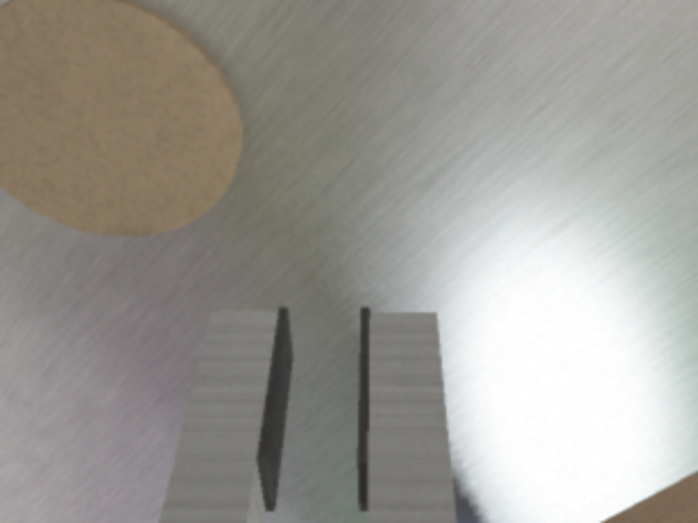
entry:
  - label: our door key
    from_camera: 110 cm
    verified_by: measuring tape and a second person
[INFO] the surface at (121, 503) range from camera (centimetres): 39
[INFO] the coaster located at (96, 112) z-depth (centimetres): 23
